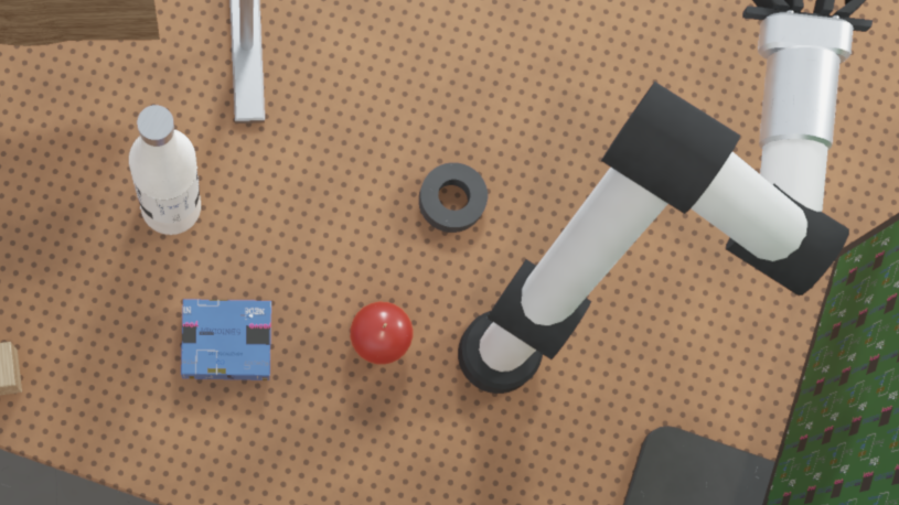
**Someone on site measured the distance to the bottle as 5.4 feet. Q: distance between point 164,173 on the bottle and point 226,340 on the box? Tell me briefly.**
0.8 feet

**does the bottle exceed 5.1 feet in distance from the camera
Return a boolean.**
true

